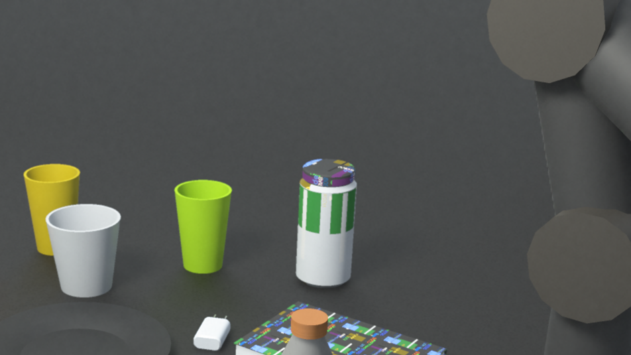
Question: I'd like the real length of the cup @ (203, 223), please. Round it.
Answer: Roughly 12 centimeters

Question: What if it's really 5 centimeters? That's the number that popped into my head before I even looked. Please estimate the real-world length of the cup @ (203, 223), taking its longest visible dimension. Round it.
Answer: Roughly 12 centimeters

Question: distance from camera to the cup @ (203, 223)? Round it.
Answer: Roughly 131 centimeters

